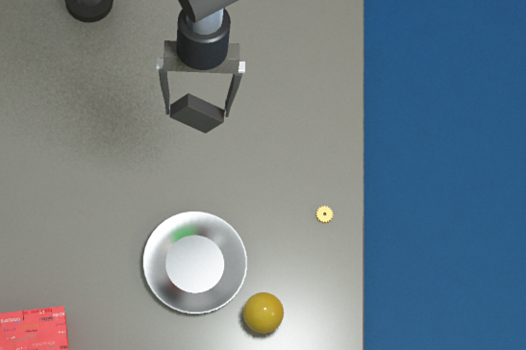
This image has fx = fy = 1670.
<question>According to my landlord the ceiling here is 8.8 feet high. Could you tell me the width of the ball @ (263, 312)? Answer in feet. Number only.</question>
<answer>0.2</answer>
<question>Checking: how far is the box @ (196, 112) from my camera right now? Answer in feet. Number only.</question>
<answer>8.2</answer>
